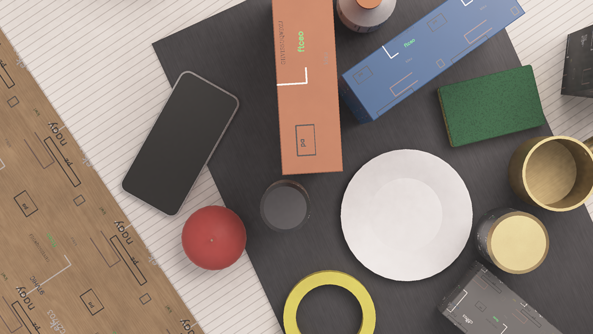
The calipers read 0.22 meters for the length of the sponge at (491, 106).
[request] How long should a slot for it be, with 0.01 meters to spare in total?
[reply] 0.23 meters
